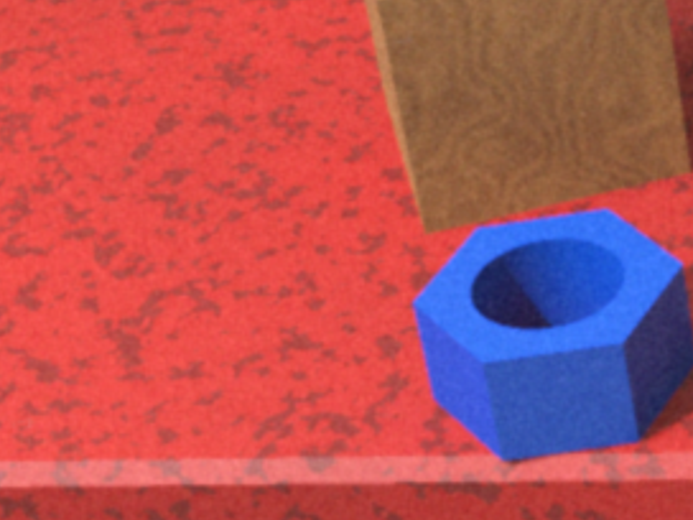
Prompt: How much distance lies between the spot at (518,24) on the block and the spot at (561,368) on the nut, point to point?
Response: 5.1cm

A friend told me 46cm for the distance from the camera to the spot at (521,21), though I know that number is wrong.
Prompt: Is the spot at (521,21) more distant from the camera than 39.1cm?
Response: nope

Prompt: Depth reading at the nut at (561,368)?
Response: 29.4cm

